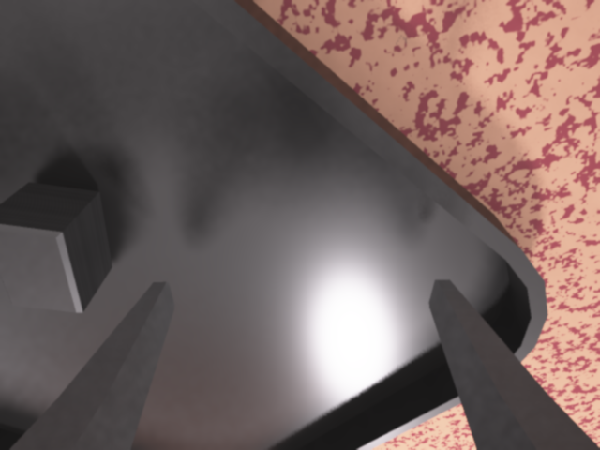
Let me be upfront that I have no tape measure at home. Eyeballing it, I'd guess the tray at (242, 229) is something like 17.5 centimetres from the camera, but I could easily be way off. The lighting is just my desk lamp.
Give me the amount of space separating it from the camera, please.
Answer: 11.5 centimetres
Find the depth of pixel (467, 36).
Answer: 8.7 centimetres
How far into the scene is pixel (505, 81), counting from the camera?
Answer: 9.2 centimetres
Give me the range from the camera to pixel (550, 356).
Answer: 15.5 centimetres
